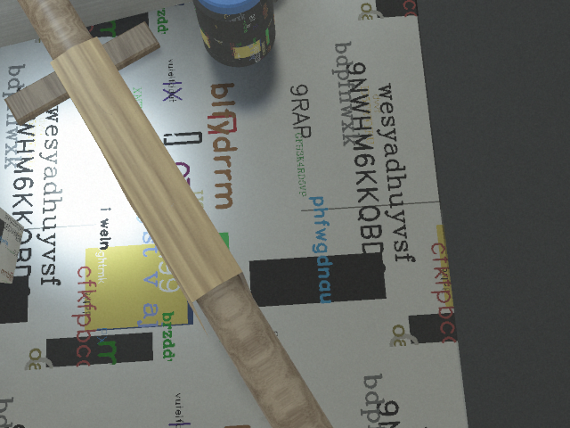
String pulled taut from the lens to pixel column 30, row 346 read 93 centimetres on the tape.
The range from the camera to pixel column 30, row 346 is 93 centimetres.
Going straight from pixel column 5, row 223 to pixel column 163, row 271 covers 18 centimetres.
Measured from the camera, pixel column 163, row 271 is 95 centimetres away.
